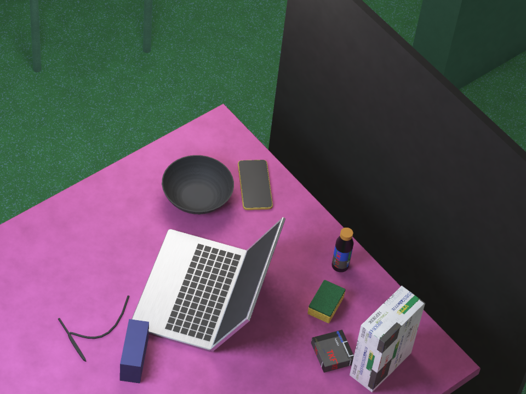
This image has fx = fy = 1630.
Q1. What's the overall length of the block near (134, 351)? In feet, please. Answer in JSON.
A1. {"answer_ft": 0.5}

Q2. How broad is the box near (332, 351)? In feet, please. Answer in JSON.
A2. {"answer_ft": 0.3}

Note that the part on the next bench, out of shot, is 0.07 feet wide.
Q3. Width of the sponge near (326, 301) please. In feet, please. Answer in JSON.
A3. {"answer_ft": 0.2}

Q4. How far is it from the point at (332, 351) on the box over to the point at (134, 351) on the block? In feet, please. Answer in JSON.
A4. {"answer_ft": 1.5}

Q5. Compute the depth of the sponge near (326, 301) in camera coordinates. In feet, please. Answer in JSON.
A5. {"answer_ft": 12.8}

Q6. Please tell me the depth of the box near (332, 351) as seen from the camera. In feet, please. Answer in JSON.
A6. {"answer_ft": 12.6}

